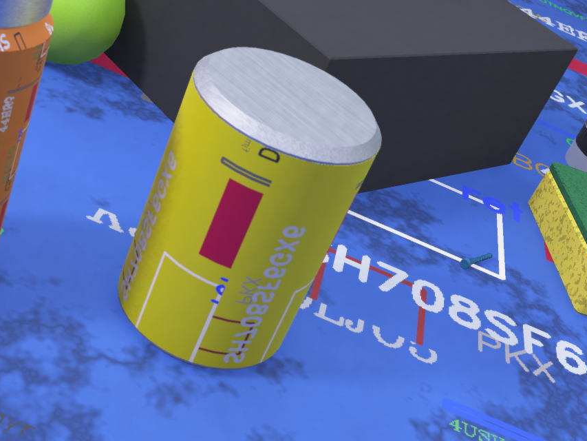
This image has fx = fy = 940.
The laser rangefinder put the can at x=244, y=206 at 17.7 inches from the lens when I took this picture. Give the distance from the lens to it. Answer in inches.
17.7

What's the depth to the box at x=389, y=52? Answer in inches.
25.3

